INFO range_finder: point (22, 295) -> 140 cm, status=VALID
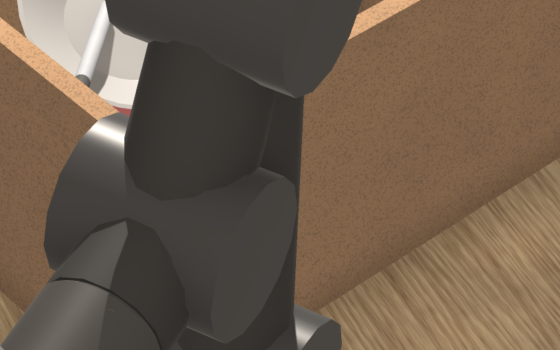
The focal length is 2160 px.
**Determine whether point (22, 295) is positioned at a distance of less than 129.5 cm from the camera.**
no

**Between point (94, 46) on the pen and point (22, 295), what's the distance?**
17 cm

